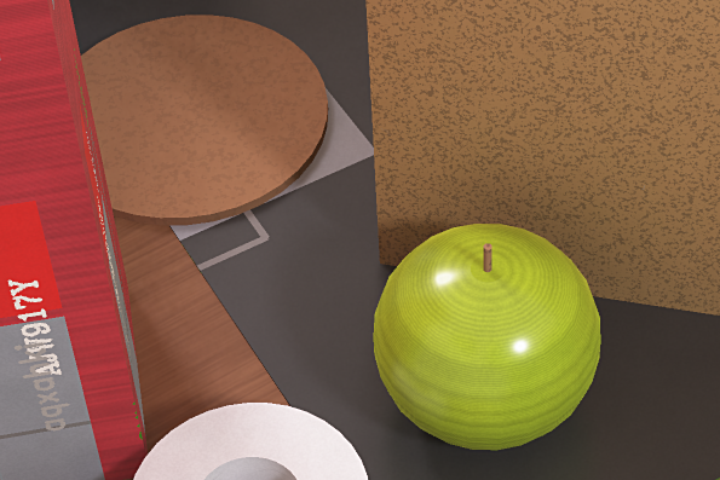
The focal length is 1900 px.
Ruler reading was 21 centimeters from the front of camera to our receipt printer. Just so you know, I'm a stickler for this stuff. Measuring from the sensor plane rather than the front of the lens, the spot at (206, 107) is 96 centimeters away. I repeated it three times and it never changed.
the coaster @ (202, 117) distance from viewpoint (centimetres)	95.5
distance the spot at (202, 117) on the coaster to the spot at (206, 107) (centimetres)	0.8
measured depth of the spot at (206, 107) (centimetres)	96
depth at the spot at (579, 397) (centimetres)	79.1
